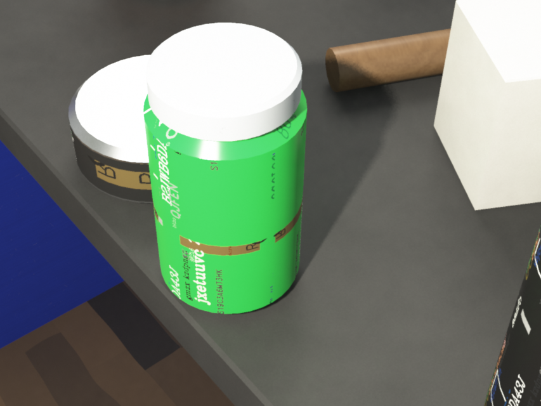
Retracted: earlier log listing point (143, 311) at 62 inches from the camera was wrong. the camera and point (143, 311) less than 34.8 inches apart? no
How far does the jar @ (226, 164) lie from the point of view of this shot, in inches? Roughly 13.1 inches from the viewpoint.
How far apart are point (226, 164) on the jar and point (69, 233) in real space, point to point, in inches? Around 35.2 inches.
